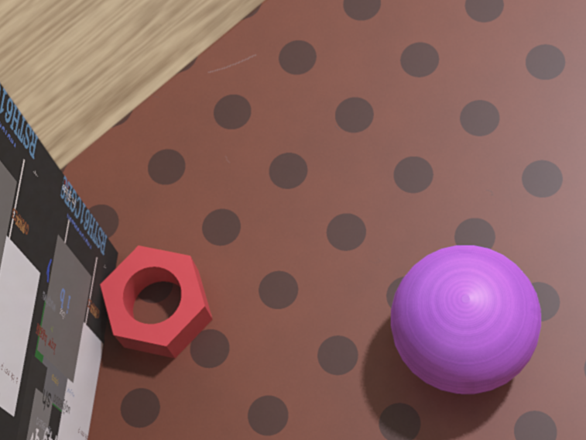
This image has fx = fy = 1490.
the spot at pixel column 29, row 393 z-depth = 51.8 centimetres
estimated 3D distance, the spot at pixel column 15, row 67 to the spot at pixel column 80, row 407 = 115.7 centimetres
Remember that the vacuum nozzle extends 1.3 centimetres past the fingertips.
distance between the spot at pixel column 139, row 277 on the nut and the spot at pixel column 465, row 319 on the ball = 14.1 centimetres
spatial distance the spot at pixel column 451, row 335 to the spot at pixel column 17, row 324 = 15.8 centimetres
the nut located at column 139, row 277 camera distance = 60.8 centimetres
